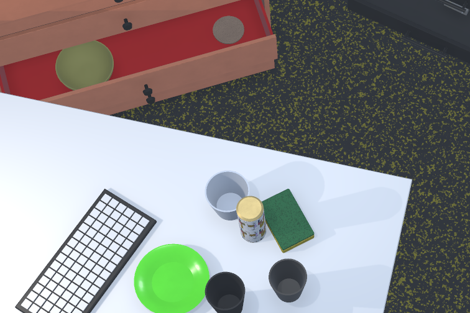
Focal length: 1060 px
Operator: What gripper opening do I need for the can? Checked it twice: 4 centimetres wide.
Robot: Based on your figure, 4 centimetres.
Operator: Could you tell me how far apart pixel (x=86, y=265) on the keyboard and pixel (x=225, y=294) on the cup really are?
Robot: 23 centimetres
